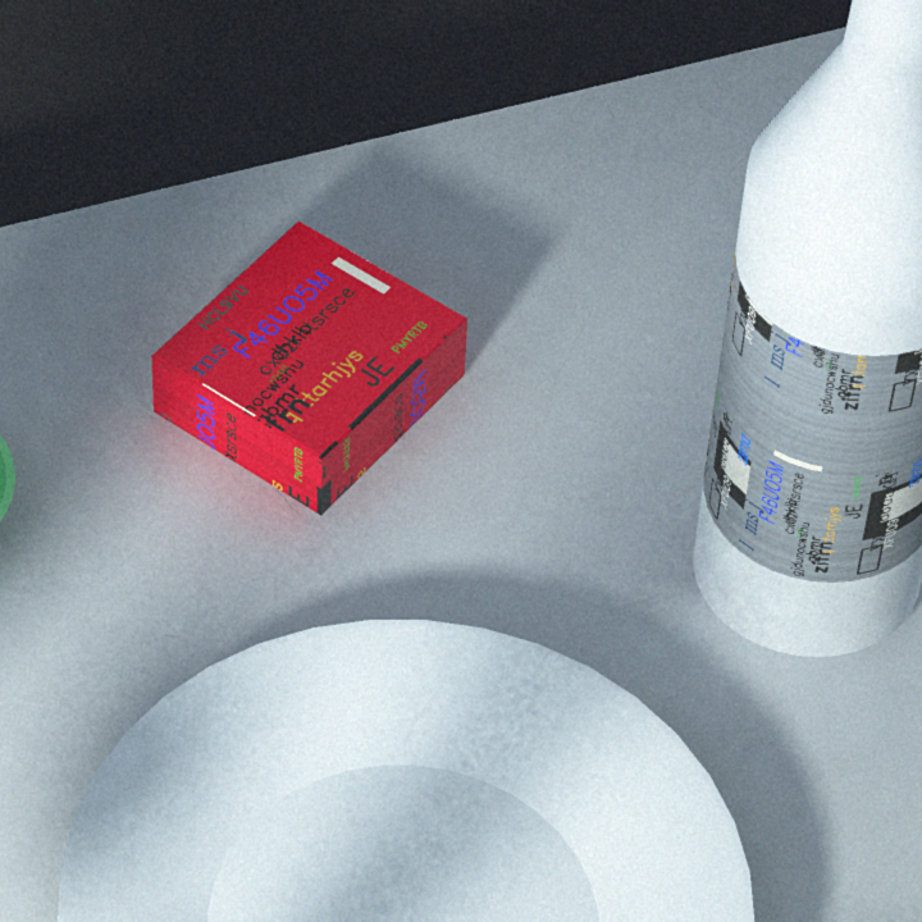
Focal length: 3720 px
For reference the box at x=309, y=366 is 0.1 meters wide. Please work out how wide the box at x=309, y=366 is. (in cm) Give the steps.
True span ≈ 10.0 cm (given)
There's nothing to calculate: the width is 10.0 cm.
